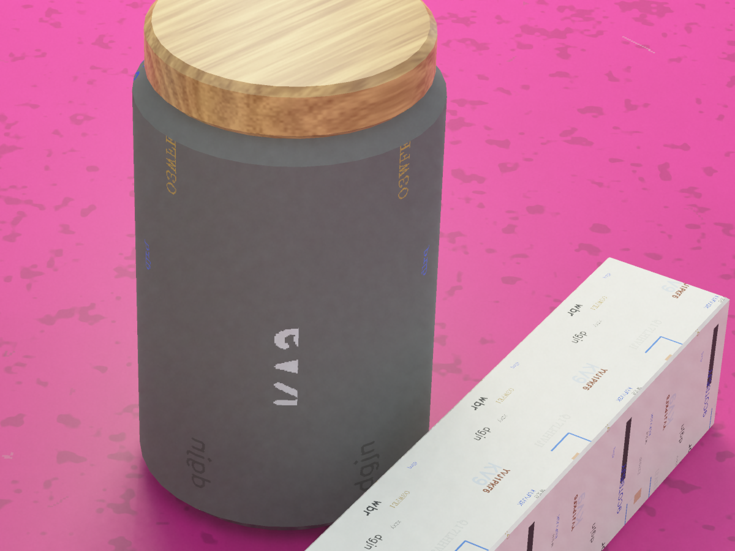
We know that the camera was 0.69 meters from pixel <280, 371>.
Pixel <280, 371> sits 0.69 meters from the camera.
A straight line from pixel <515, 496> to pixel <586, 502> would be 0.037 meters long.
